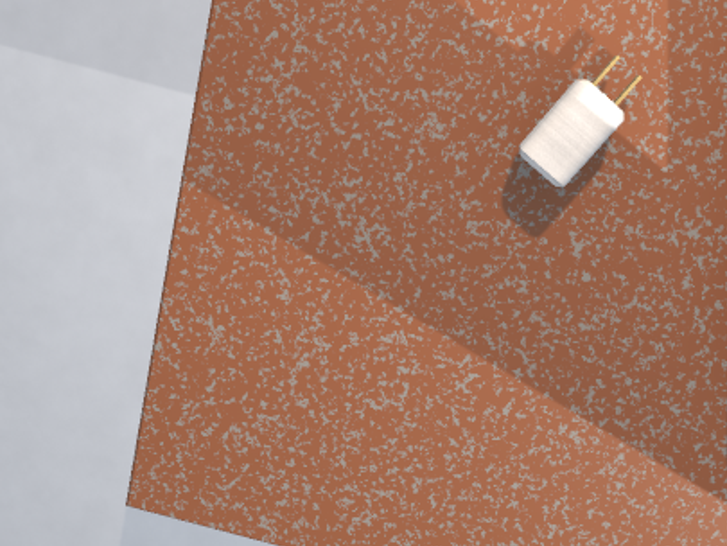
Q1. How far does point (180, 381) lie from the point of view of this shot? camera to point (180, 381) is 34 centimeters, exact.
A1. 34 centimeters

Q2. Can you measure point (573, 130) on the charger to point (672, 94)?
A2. 4.3 centimeters

